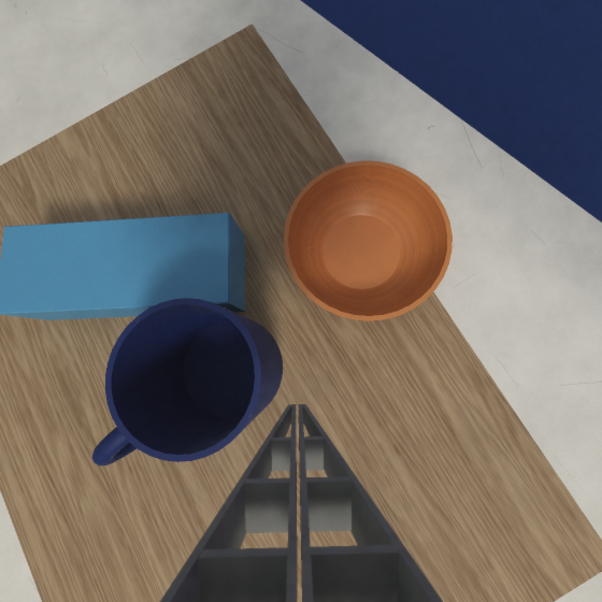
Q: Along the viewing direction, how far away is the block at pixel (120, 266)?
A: roughly 8 in
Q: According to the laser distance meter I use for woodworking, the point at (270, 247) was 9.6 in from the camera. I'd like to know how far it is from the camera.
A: 9.6 in
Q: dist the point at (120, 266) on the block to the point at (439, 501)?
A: roughly 9.9 in
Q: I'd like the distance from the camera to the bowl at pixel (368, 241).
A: roughly 9.3 in
